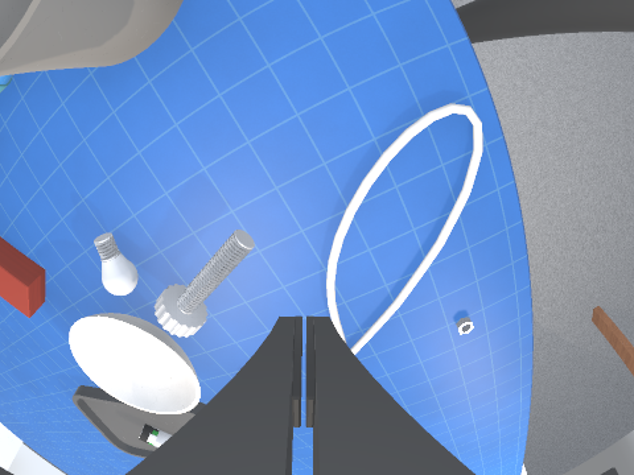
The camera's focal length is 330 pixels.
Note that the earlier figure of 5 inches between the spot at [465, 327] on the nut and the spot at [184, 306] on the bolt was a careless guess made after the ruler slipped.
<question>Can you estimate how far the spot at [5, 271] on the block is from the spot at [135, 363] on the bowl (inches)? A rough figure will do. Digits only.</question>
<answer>5</answer>
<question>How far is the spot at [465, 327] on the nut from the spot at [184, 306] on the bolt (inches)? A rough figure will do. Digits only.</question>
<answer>7</answer>
